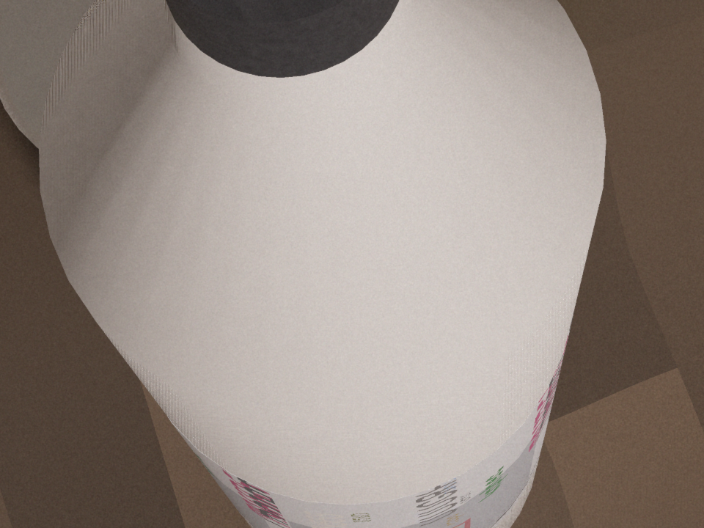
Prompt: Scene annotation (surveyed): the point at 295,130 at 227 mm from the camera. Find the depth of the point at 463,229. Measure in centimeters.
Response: The depth is 24.9 cm.

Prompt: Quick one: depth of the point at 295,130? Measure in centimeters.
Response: Based on your figure, 22.7 cm.

